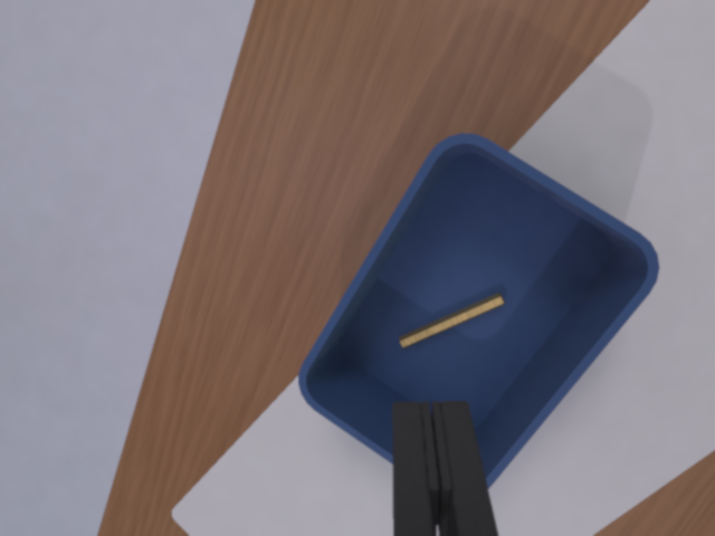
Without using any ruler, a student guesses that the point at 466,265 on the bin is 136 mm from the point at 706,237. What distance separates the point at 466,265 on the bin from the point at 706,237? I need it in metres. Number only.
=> 0.139
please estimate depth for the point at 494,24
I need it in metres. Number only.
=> 0.254
